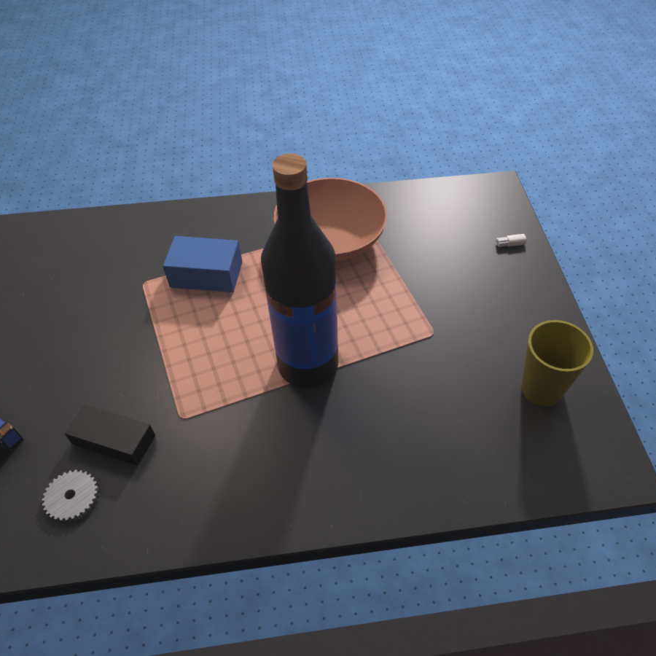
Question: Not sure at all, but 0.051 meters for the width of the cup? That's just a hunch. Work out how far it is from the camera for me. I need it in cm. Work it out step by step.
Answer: Actual size ≈ 7.1 cm
Opposite edges: (527, 343), (575, 380)
Size in pixels = sqrt((575 - 527)^2 + (380 - 343)^2) = 61 px
Focal length ≈ 640 px
Depth = focal length * actual size / size in pixels = 640 * 7.1 / 61 = 74.5 cm
